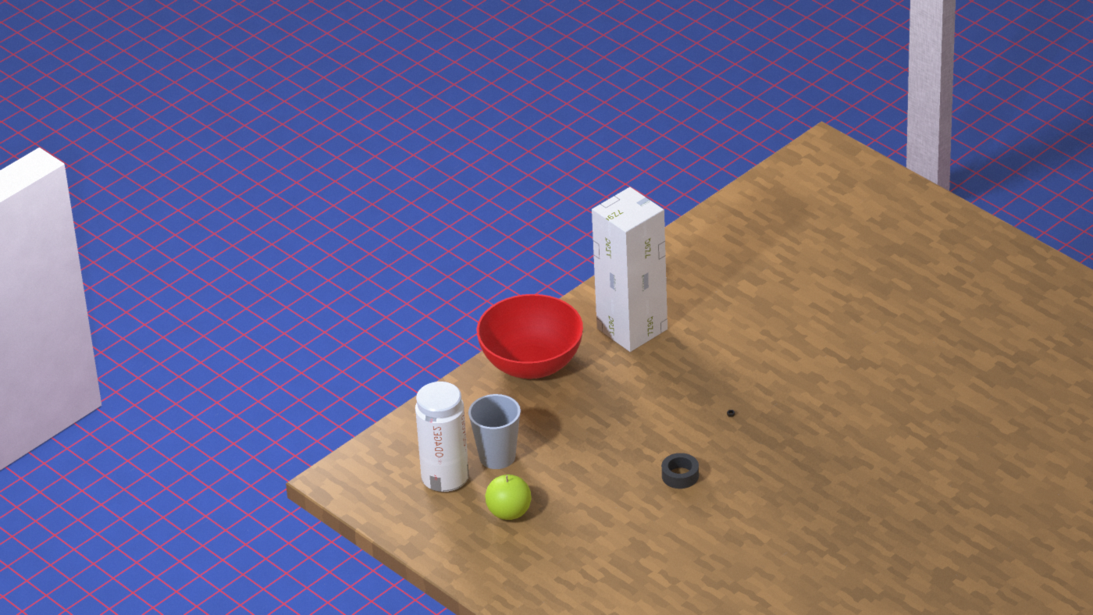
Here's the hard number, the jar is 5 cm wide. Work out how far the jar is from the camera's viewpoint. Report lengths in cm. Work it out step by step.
Actual size = 5.0 cm (your figure)
Opposite edges: (418, 438), (465, 434)
Size in pixels = sqrt((465 - 418)**2 + (438 - 434)**2) = 47 px
Focal length ~ 3880 px
Distance = focal length * actual size / size in pixels = 3880 * 5.0 / 47 = 412.8 cm
